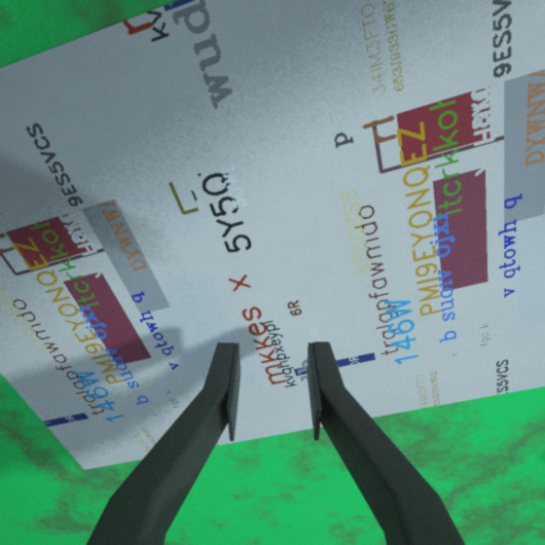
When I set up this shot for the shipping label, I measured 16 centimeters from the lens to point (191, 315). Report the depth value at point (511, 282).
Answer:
approx. 14.9 centimeters
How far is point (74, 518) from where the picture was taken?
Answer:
approx. 23.9 centimeters
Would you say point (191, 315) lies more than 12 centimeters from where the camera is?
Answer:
yes
